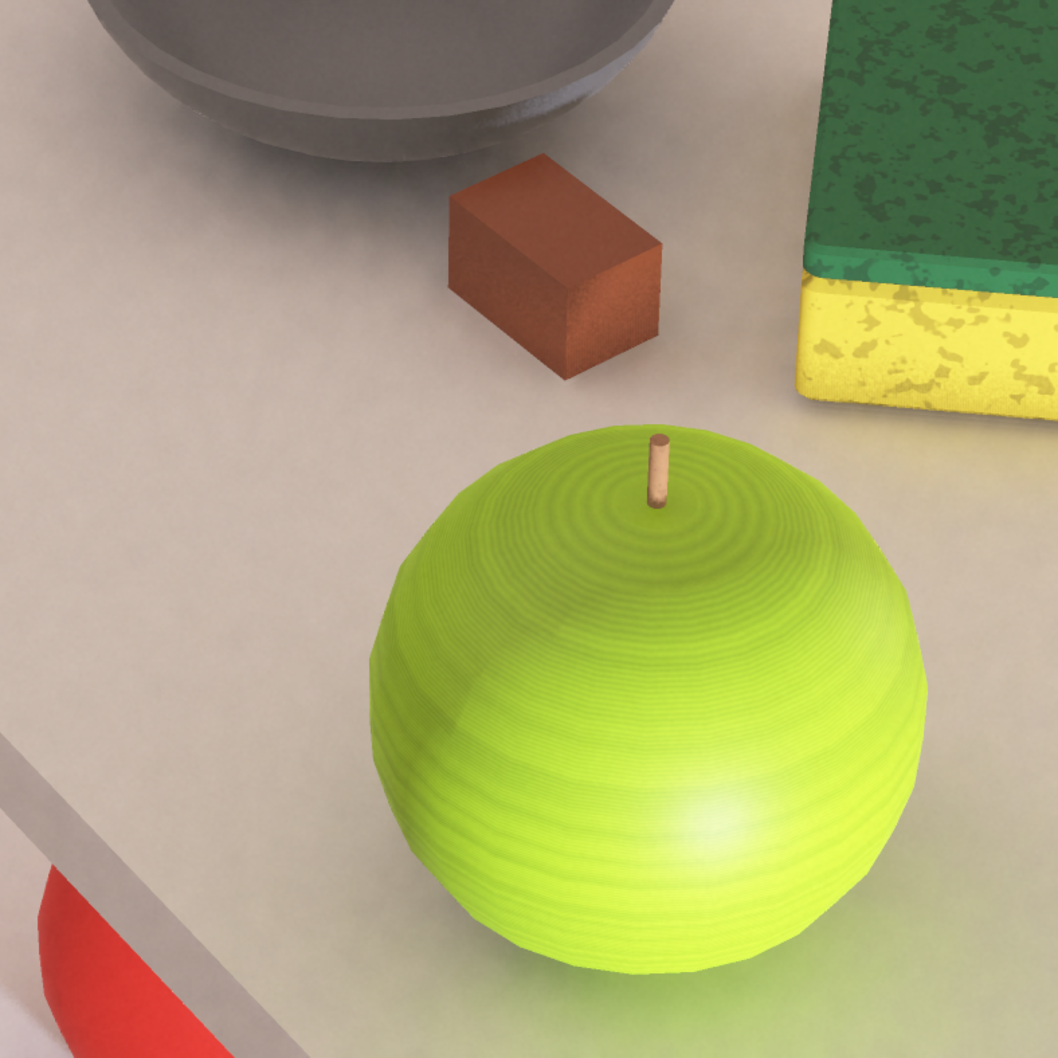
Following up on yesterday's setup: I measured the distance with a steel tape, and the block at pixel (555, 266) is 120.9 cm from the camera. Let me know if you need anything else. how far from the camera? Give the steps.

Distance from the camera = 120.9 cm (from the question)
So the depth is 120.9 cm.
